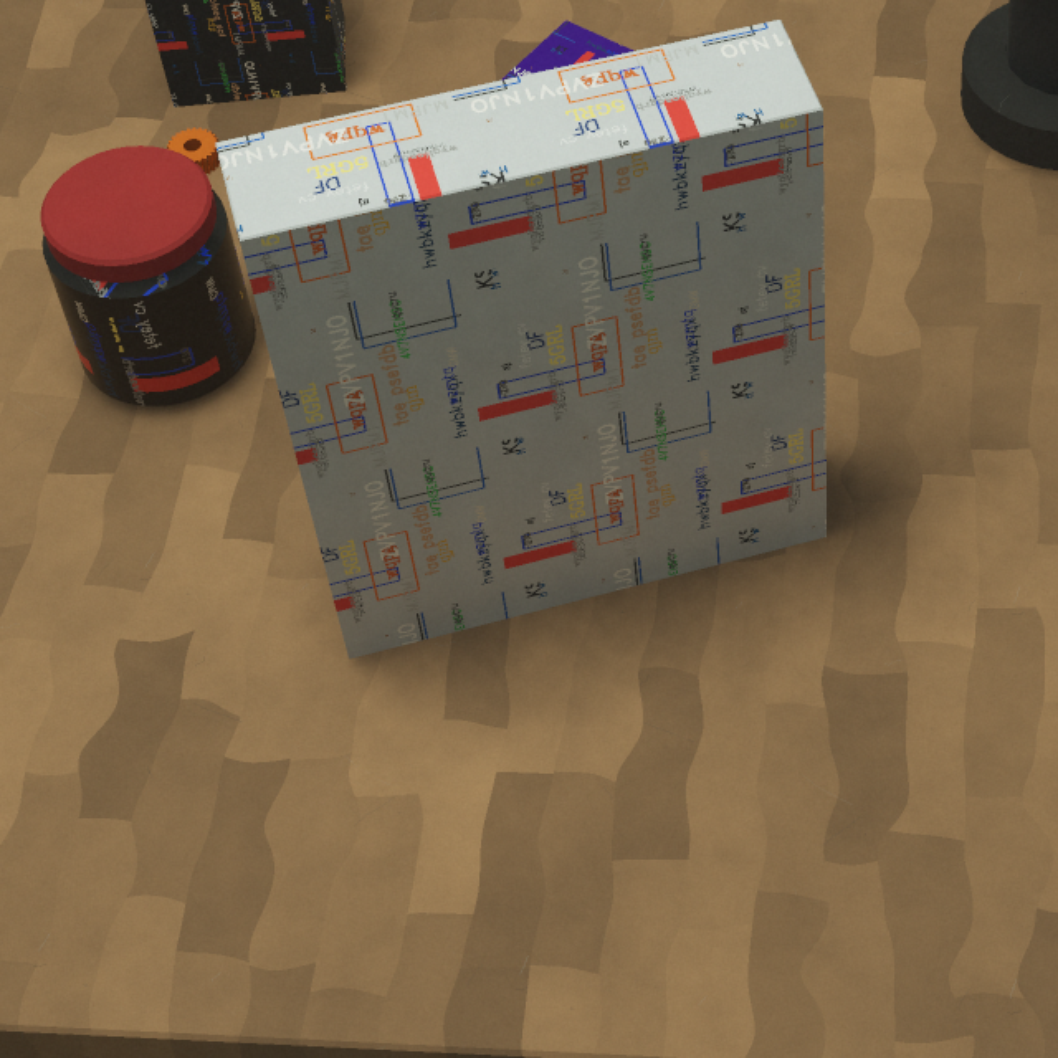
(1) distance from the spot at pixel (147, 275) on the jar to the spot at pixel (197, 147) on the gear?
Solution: roughly 20 cm
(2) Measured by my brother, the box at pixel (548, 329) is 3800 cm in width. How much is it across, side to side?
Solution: I think there's been a mix-up: it looks like 22.8 cm, not 3800 cm.
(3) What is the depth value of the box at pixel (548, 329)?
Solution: roughly 103.8 cm
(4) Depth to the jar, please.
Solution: roughly 118.9 cm
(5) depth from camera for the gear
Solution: roughly 136.8 cm
